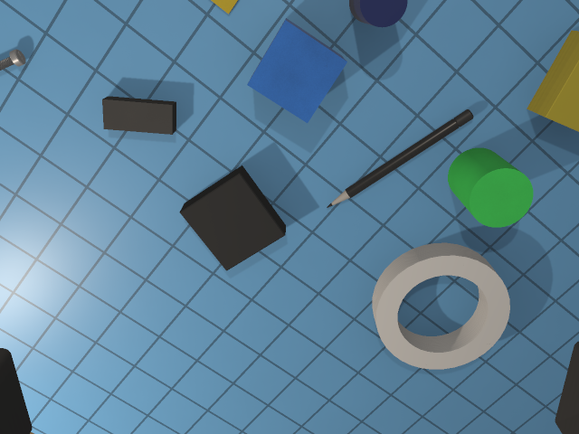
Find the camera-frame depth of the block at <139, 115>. Around 0.392 metres
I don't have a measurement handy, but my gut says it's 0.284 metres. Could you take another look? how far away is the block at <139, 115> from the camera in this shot Around 0.392 metres
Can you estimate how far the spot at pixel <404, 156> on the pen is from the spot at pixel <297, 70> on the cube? Around 0.116 metres
